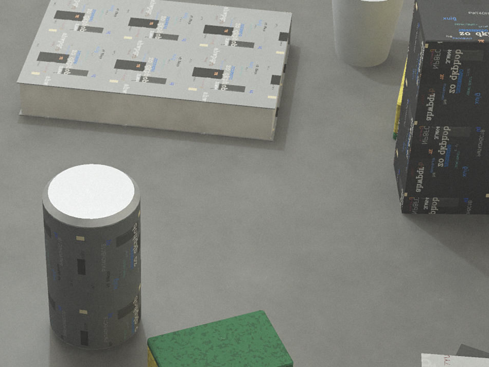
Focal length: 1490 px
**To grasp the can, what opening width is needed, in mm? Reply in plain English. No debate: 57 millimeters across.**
57 millimeters

